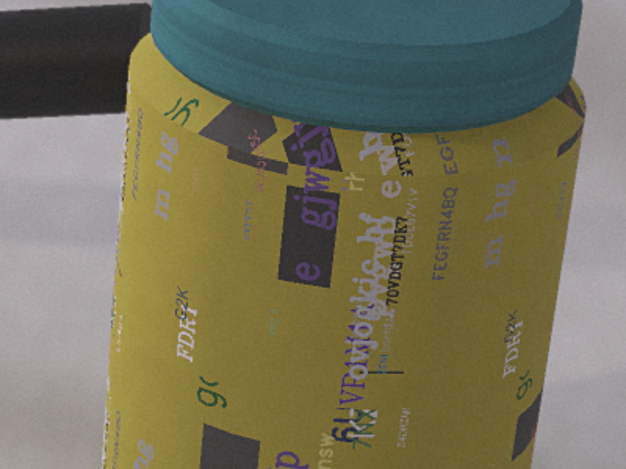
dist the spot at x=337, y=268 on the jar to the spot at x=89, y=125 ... 246 mm
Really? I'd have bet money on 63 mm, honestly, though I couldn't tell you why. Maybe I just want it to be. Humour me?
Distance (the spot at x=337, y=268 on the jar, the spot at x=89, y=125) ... 246 mm
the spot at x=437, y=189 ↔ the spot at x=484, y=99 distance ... 16 mm
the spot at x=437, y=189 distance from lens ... 427 mm
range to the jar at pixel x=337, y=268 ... 431 mm
